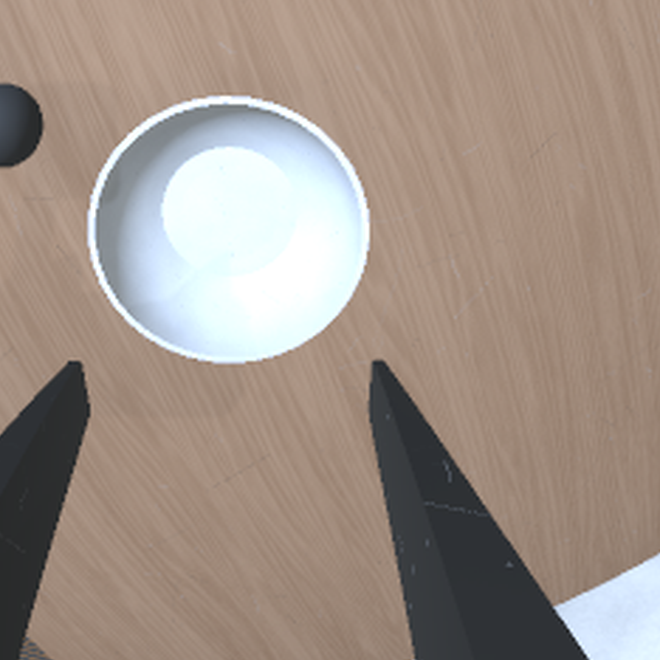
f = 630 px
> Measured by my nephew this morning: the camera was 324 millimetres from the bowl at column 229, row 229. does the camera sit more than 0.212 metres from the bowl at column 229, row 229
yes
